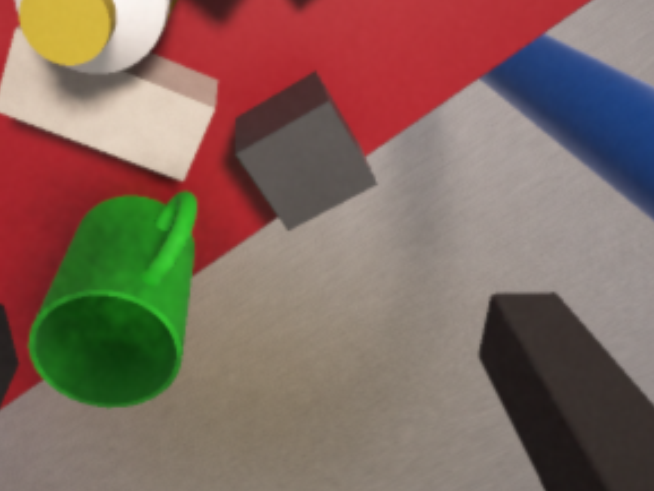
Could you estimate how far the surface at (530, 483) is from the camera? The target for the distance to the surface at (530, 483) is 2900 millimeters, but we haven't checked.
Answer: The camera depth at the surface at (530, 483) is 2130 millimeters.
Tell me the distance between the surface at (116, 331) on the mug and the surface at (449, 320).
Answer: The segment joining the surface at (116, 331) on the mug and the surface at (449, 320) has a length of 1437 millimeters.
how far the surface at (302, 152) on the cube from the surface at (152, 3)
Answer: Straight-line distance, the surface at (302, 152) on the cube to the surface at (152, 3): 110 millimeters.
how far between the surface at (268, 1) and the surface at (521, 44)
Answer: The 3D distance between the surface at (268, 1) and the surface at (521, 44) comes to 142 millimeters.
